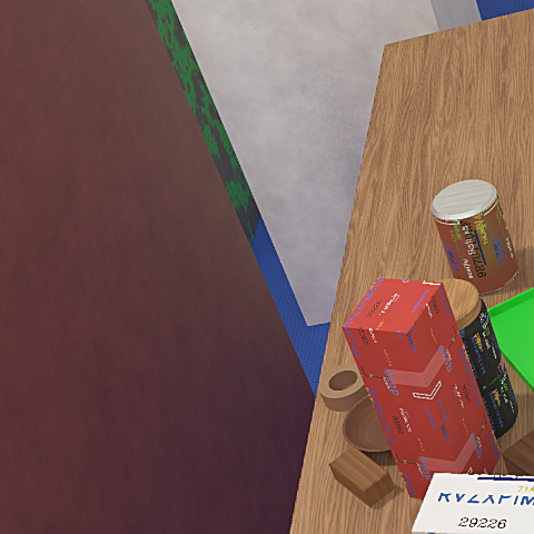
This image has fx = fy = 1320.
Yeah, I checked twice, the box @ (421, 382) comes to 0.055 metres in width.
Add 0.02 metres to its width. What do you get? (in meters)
0.075
